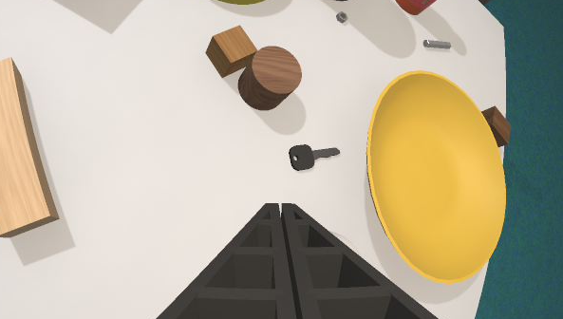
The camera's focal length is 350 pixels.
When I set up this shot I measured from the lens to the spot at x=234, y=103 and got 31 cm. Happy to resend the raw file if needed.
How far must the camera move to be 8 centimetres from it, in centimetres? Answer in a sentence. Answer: Going by the figure you gave, it's 23 centimetres.
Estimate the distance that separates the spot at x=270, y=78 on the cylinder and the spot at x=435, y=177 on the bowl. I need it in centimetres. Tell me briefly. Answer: Straight line: 23 centimetres.
